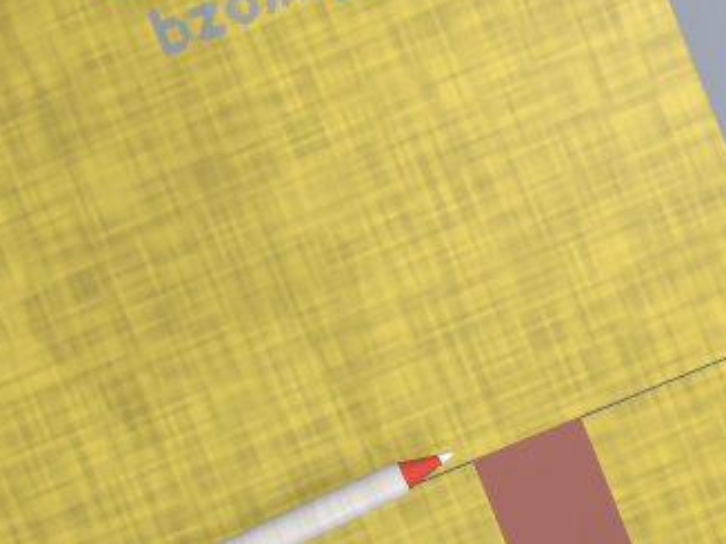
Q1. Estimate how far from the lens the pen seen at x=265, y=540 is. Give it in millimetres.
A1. Looks like 166 millimeters.

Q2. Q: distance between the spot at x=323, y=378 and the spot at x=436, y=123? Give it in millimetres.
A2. I get 86 millimeters.

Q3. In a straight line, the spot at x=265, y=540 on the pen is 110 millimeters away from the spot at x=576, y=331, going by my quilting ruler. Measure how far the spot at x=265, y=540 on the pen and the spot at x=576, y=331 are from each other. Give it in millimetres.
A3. Based on your figure, 110 millimeters.

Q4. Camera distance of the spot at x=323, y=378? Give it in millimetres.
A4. It's 175 millimeters away.

